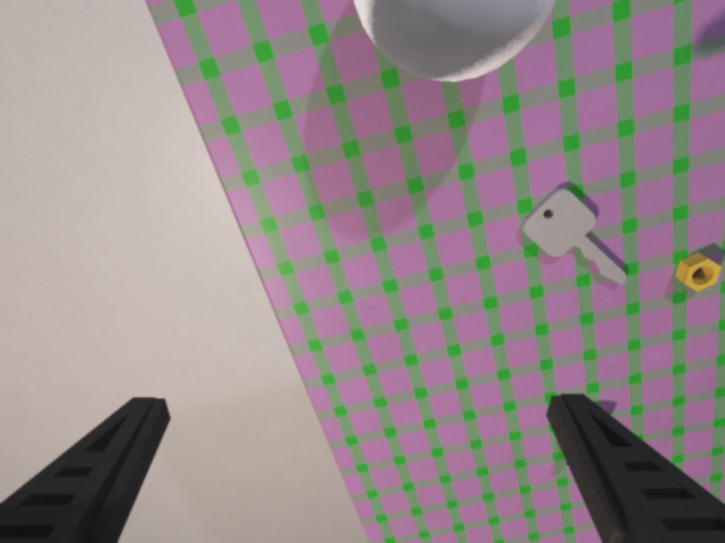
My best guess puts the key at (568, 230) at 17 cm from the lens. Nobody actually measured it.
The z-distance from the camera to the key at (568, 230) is 19.1 cm.
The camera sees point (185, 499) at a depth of 159.8 cm.
